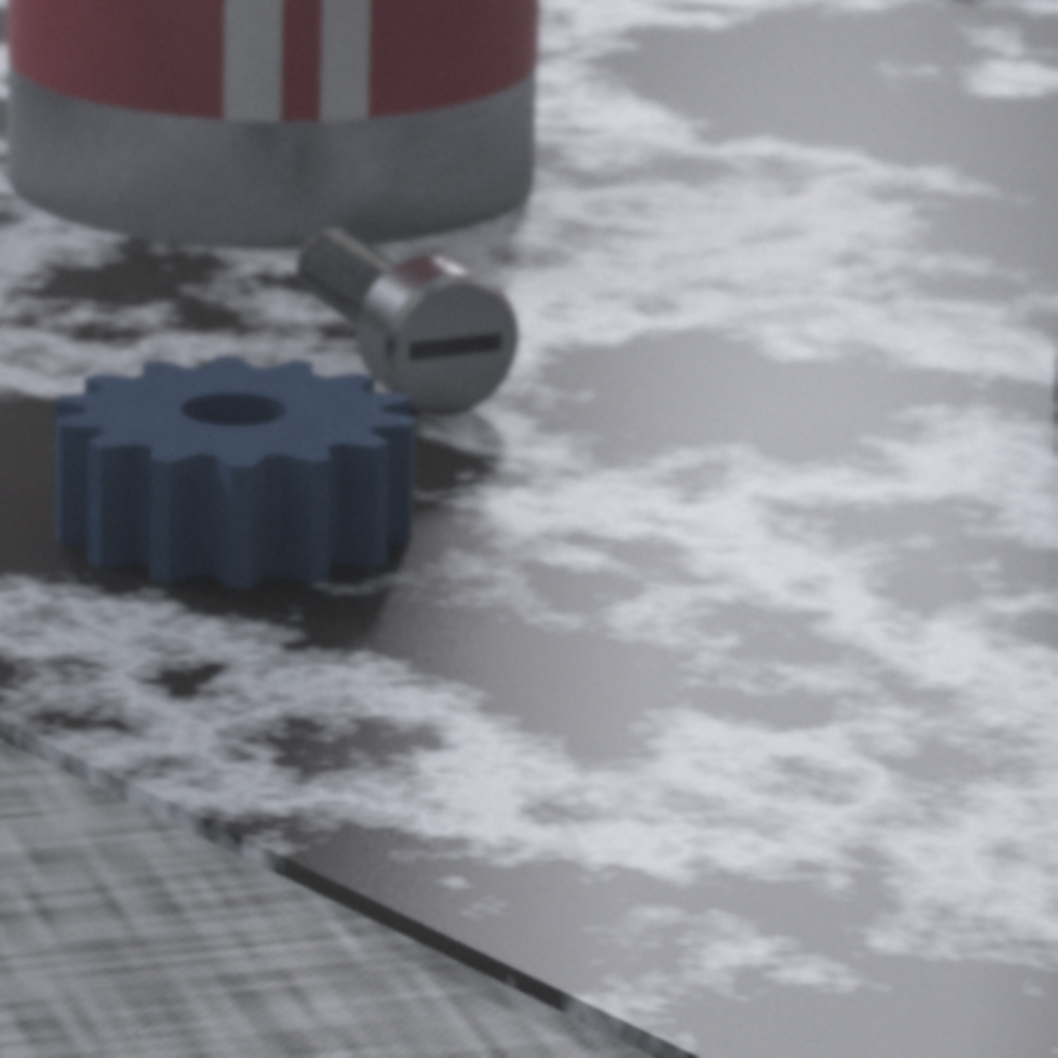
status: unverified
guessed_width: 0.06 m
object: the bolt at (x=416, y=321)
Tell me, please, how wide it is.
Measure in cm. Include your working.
Depth ≈ 58.5 cm
Edge pixels: (365, 370), (441, 256)
Size in pixels = √((441 − 365)² + (370 − 256)²) = 137 px
Focal length ≈ 5690 px
True size = depth × size in pixels / focal length = 58.5 × 137 / 5690 = 1.4 cm
